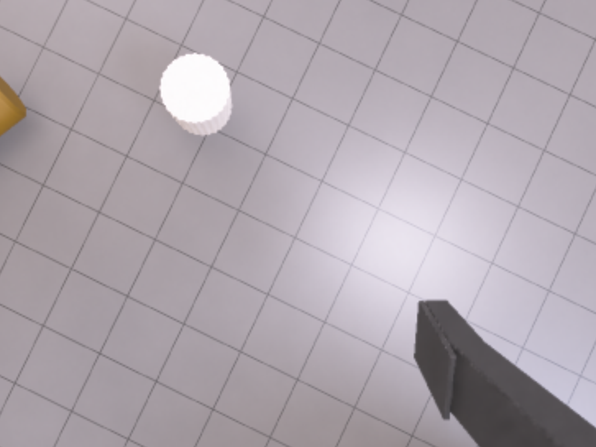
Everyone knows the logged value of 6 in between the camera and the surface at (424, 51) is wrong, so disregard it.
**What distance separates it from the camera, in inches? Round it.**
7 in.

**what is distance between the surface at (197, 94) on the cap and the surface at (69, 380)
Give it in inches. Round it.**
4 in.

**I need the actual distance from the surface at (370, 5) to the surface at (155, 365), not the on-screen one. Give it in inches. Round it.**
5 in.

